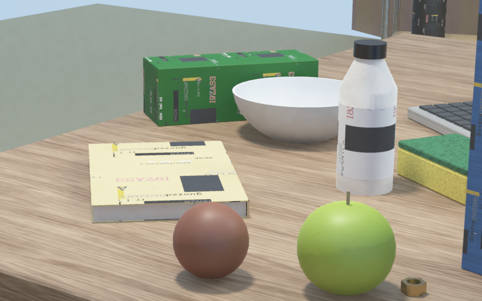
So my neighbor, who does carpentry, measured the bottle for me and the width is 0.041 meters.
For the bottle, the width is 0.041 meters.
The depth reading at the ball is 0.656 meters.
